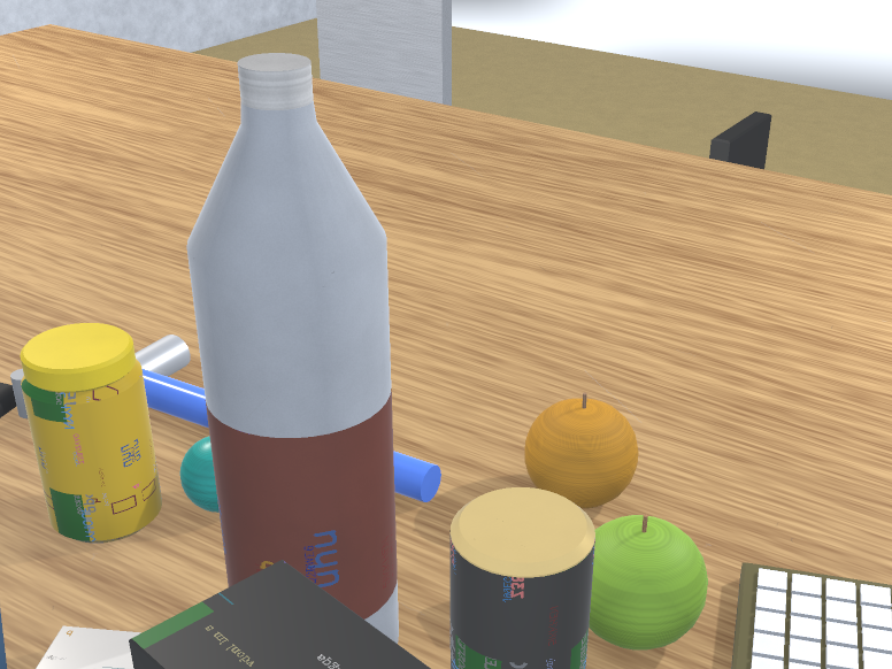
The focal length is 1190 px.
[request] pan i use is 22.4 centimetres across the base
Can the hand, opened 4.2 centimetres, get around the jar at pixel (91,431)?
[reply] No.
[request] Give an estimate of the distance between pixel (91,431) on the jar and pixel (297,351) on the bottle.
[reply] 22 centimetres.
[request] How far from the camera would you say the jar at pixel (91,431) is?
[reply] 67.3 centimetres.
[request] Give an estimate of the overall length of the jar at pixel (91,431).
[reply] 13.1 centimetres.
